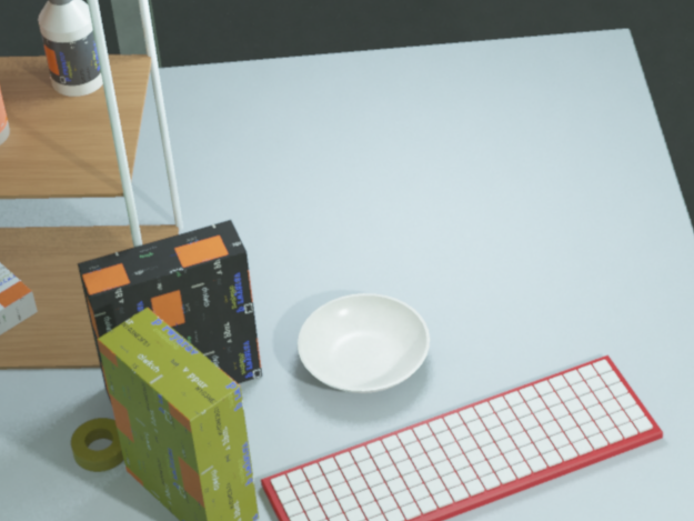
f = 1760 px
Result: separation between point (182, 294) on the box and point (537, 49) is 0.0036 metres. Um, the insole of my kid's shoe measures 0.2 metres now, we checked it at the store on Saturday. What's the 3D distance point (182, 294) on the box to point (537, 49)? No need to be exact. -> That 0.0036 metres doesn't fit this picture. I'd estimate 0.8 metres.
